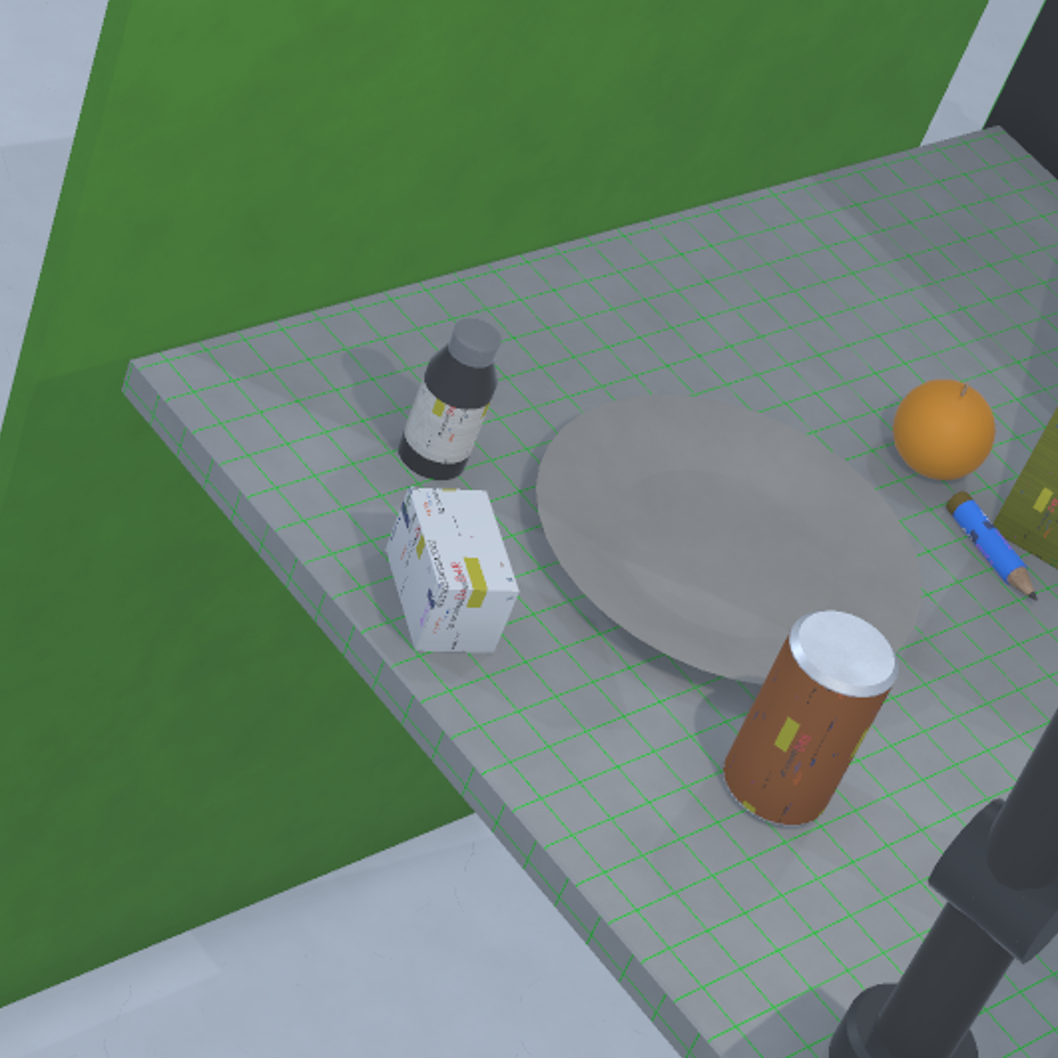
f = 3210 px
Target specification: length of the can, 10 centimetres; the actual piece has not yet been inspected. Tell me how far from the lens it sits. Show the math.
Actual size ~ 13.1 cm
Edges: (759, 815), (861, 621)
Size in pixels = sqrt((861 - 759)**2 + (815 - 621)**2) = 219 px
Depth = focal length * actual size / size in pixels = 3210 * 13.1 / 219 = 192.0 cm
